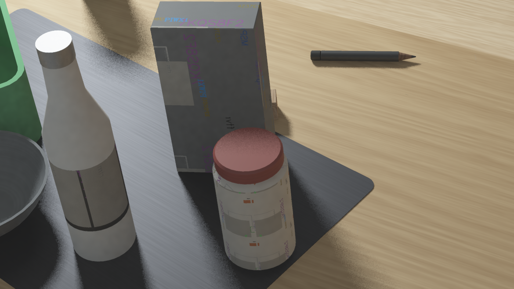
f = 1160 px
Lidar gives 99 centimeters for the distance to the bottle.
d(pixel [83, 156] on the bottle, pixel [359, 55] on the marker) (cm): 39
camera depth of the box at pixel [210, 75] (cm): 107
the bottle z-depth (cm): 99
